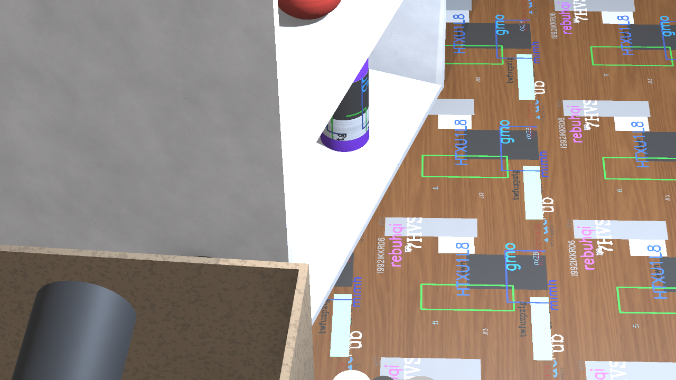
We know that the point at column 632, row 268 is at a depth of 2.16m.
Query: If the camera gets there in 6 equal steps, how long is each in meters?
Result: 0.36
